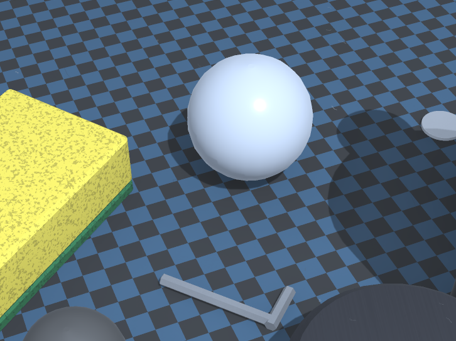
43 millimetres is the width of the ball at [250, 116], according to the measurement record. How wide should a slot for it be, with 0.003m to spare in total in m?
0.046m
